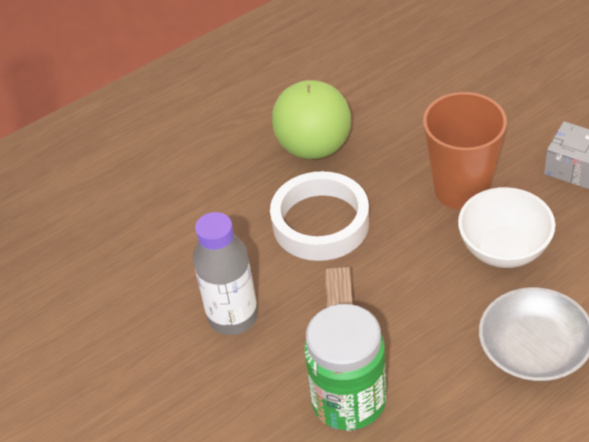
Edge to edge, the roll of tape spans 3.7 inches.
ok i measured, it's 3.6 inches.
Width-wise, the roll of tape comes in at 3.6 inches.
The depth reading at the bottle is 37.1 inches.
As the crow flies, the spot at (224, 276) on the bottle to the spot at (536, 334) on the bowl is 10.9 inches.
